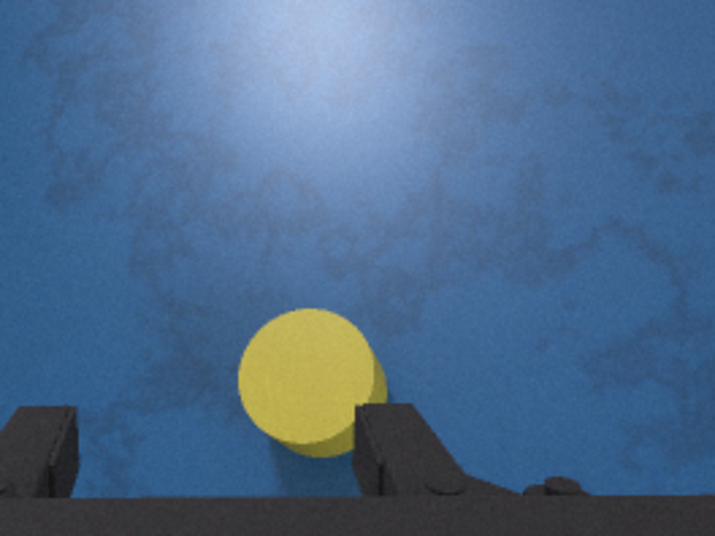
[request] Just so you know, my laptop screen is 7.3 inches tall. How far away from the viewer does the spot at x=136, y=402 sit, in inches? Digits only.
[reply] 11.1
